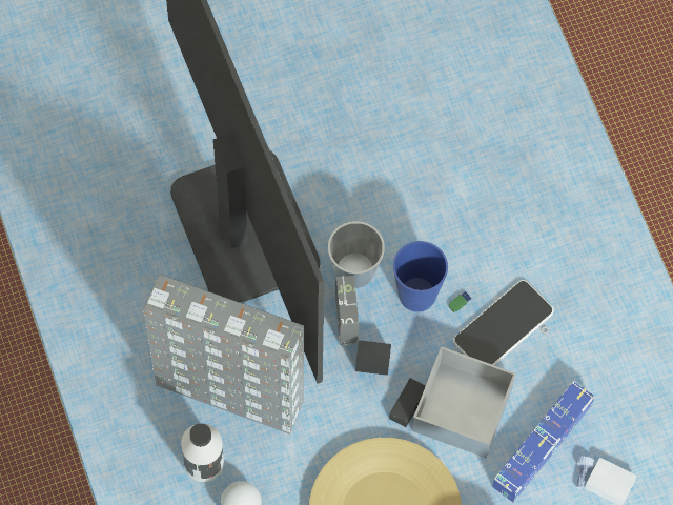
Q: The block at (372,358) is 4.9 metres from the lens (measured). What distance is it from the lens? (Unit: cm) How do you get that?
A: Distance from the camera = 490.0 cm (given)
There's nothing to calculate: the depth is 490.0 cm.
